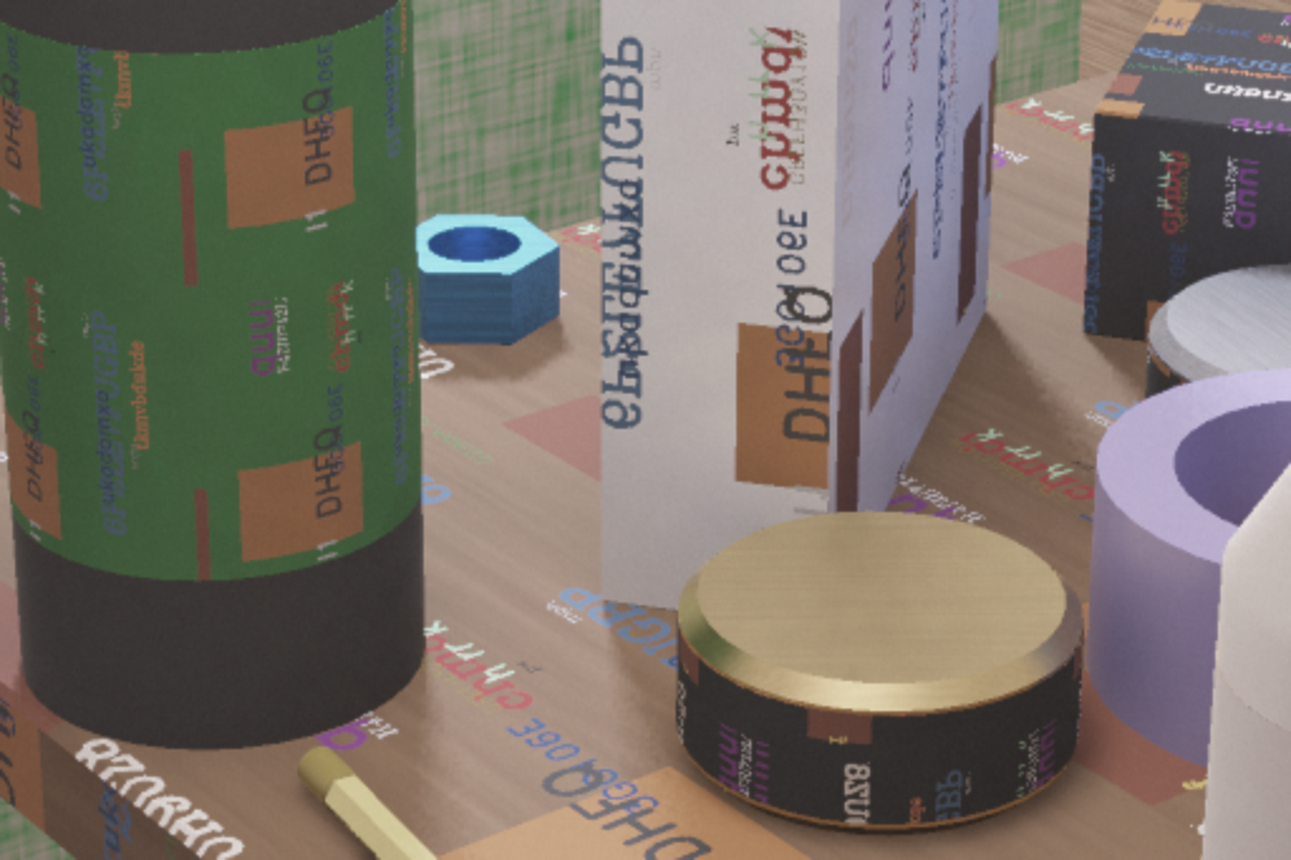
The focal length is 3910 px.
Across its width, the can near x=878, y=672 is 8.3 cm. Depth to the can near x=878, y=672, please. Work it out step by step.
True size ≈ 8.3 cm (from the question)
Edge pixels: (677, 673), (1080, 673)
Size in the image = 1080 - 677 = 403 px
Distance = focal length · true size / size in the image = 3910 · 8.3 / 403 = 80.5 cm
